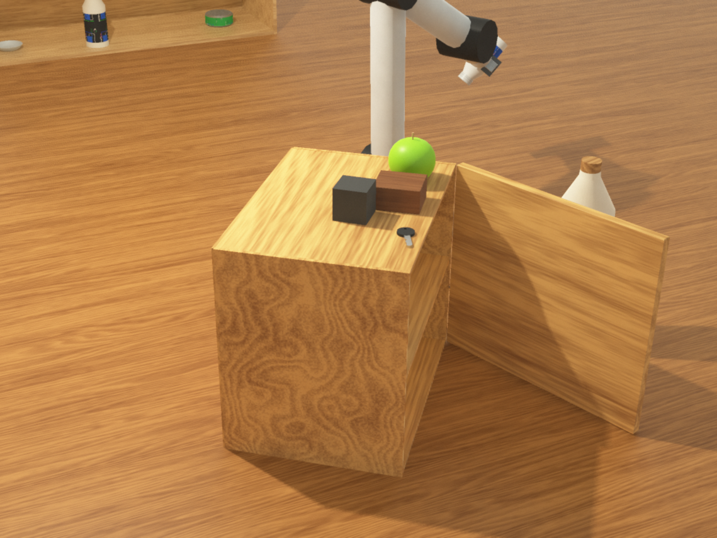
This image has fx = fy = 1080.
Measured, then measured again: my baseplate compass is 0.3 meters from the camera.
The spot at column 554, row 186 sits 2.3 meters from the camera.
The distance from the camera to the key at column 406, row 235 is 1.4 meters.
